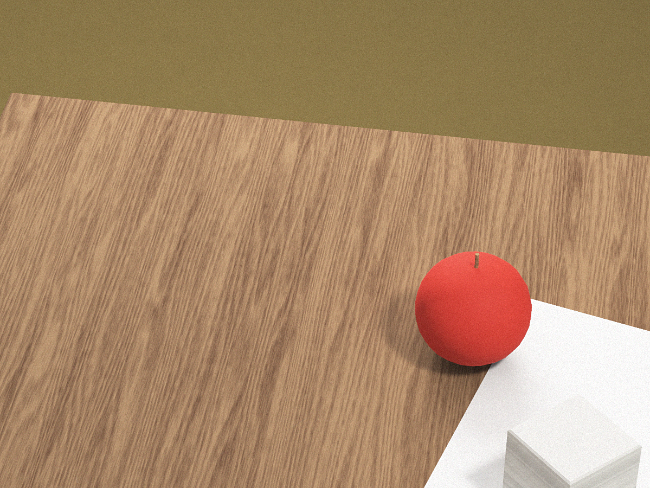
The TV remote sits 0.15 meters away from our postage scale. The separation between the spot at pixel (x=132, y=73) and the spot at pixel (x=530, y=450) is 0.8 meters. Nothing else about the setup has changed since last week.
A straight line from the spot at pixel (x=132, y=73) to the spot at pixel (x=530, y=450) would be 0.8 meters long.
